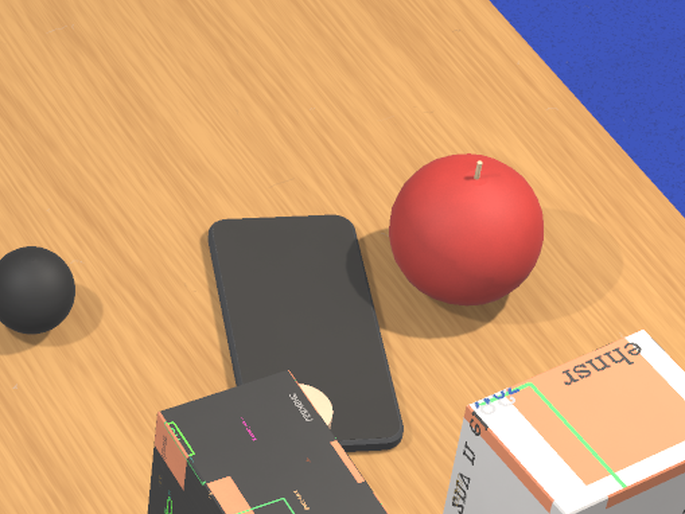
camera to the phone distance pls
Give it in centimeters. approximately 140 centimetres
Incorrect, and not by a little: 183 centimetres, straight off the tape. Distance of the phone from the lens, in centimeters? 183 centimetres
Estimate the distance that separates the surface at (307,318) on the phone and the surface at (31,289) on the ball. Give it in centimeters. approximately 18 centimetres
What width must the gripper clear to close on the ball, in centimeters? approximately 5 centimetres
